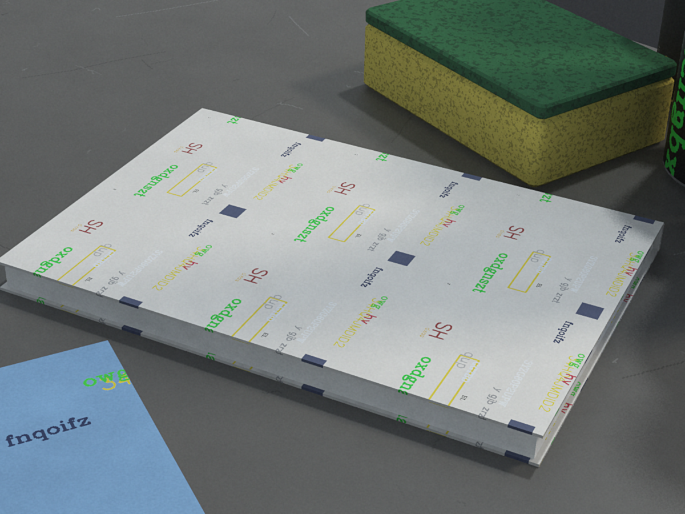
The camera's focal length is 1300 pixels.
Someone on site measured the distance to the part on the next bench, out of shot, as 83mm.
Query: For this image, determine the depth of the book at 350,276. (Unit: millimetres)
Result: 415 mm or so.
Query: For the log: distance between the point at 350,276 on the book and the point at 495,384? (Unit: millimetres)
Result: Close to 68 mm.
